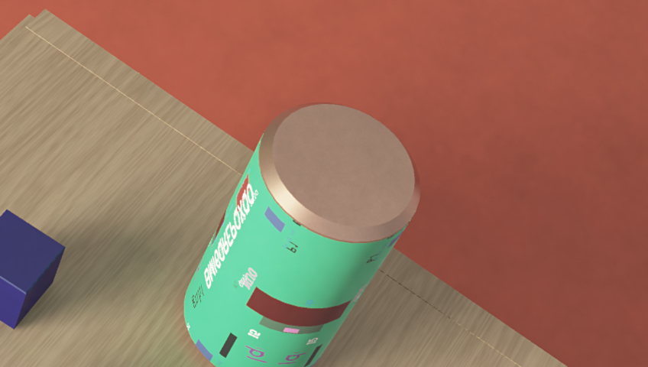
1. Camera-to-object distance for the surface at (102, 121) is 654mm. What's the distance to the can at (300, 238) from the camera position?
525mm
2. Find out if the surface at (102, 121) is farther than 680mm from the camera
no
